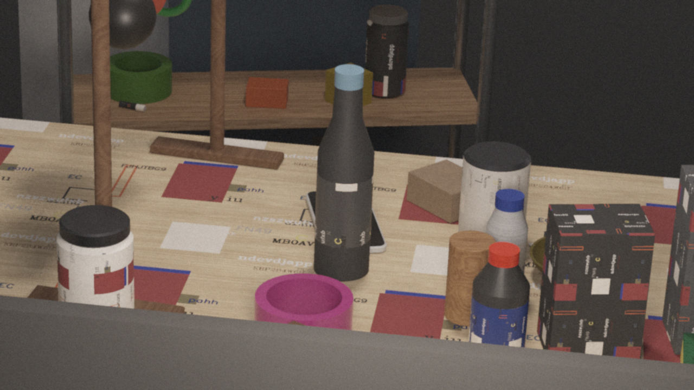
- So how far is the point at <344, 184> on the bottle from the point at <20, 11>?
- The distance is about 2.1 metres.
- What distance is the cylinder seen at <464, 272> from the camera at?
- 1.93 metres or so.
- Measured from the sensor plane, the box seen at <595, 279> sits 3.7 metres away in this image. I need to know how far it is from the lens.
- Depth: 3.7 metres.
